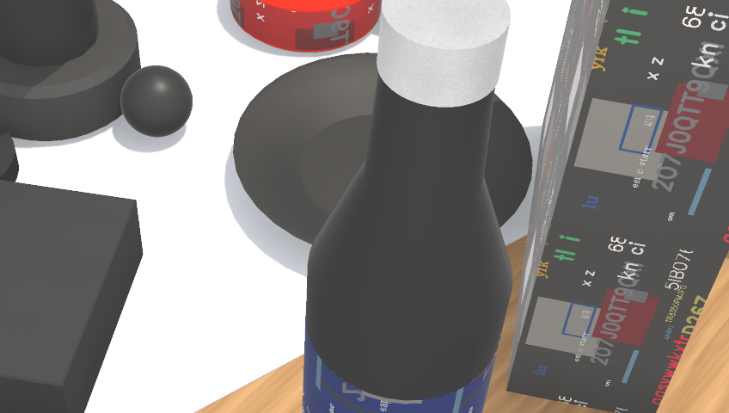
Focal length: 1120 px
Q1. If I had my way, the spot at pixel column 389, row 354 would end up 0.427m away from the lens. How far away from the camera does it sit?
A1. 0.308m.

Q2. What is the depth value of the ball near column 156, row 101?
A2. 0.531m.

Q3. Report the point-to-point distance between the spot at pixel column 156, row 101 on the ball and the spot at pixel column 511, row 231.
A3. 0.179m.

